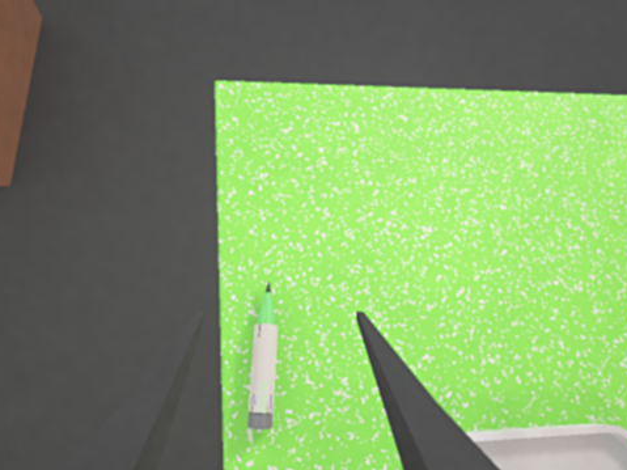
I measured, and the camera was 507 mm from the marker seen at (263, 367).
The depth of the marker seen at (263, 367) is 507 mm.
